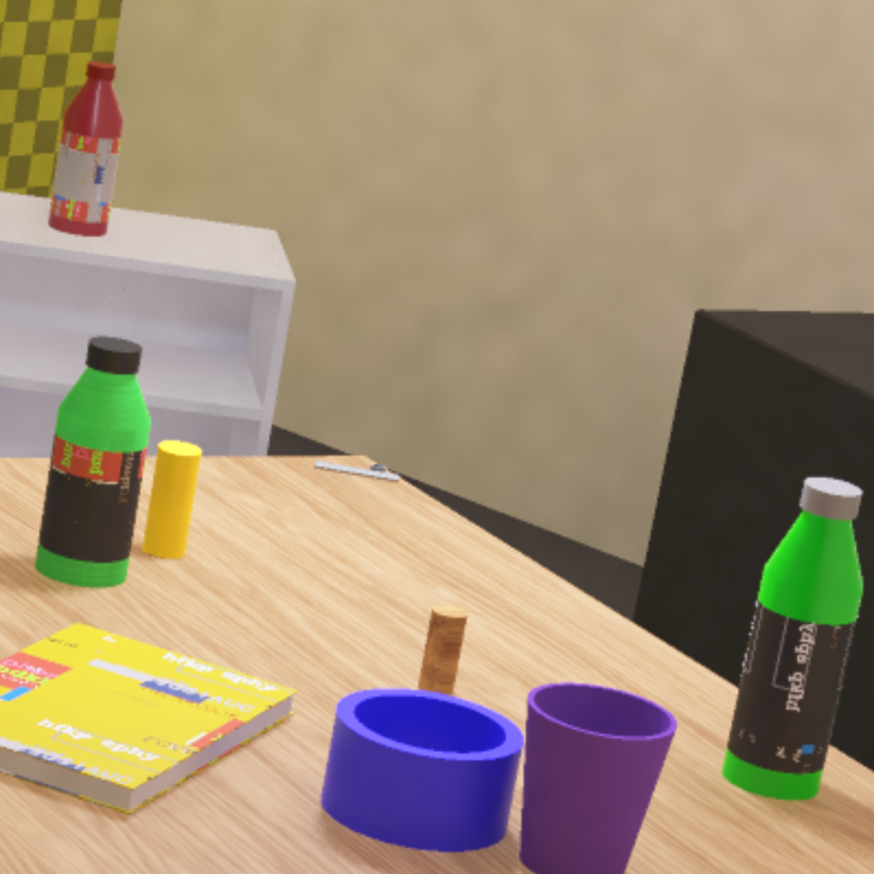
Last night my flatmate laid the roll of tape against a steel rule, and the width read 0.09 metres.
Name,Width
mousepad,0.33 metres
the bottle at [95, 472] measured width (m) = 0.05
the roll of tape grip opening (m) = 0.09
